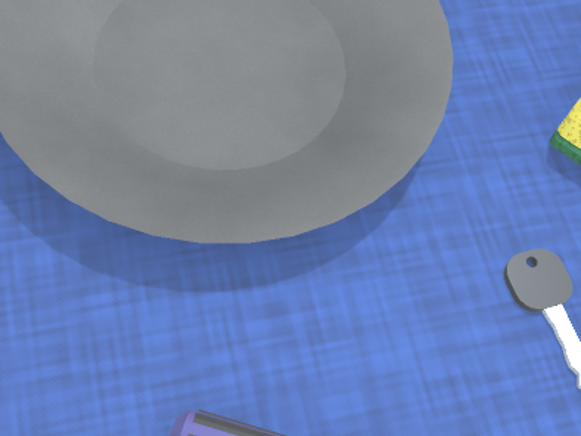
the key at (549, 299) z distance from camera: 23.5 centimetres
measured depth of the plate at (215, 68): 26.4 centimetres
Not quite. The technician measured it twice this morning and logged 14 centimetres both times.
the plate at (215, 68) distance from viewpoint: 14 centimetres
